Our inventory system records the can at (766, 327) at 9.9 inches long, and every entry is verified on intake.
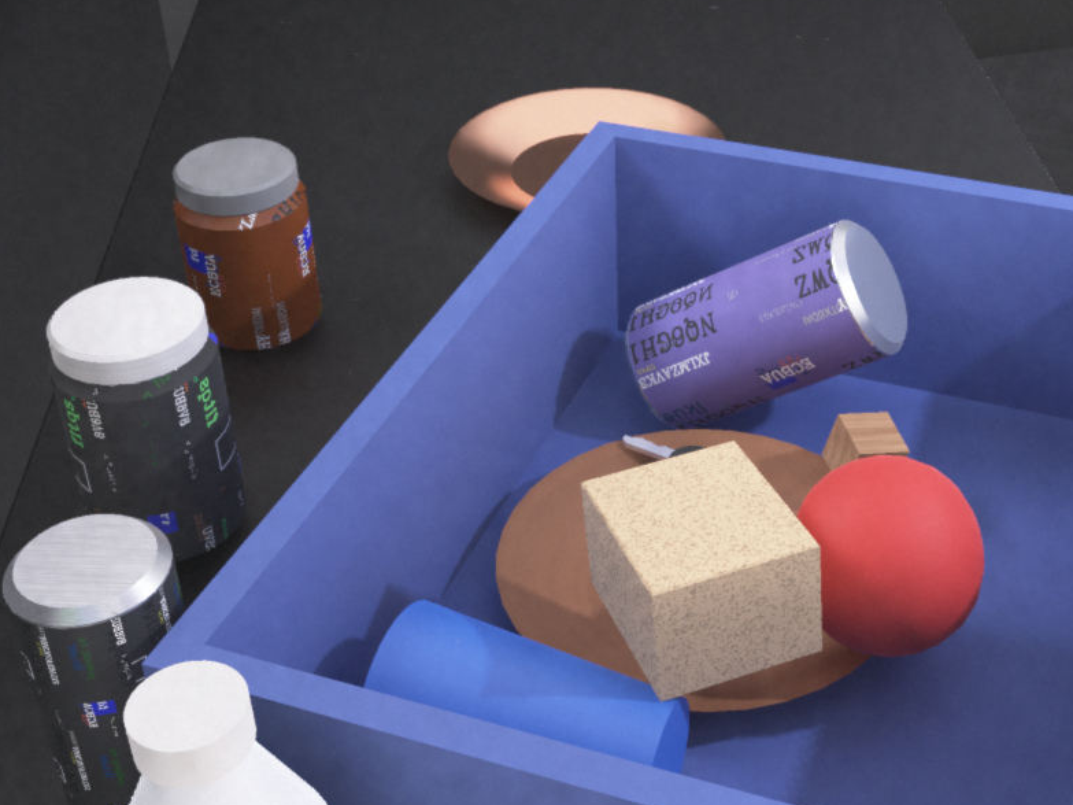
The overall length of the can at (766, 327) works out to 9.9 inches.
